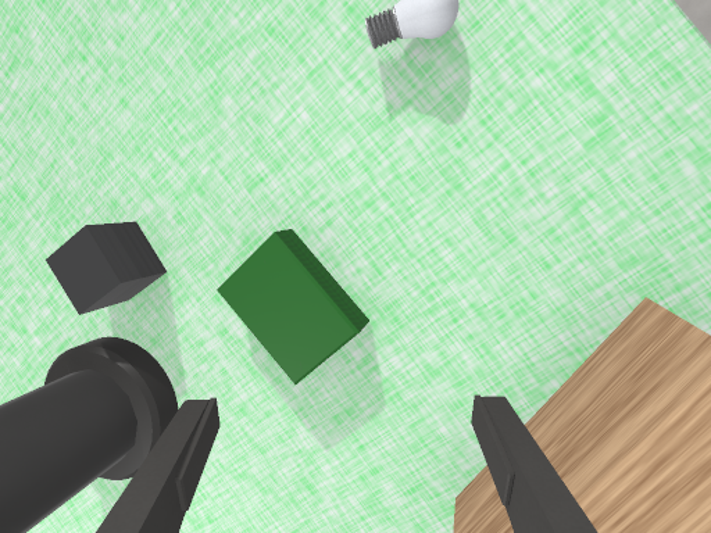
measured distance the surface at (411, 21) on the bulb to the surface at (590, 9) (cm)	7.6
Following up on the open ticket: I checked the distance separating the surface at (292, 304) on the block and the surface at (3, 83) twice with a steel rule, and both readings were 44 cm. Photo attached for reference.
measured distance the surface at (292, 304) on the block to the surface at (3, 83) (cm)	44
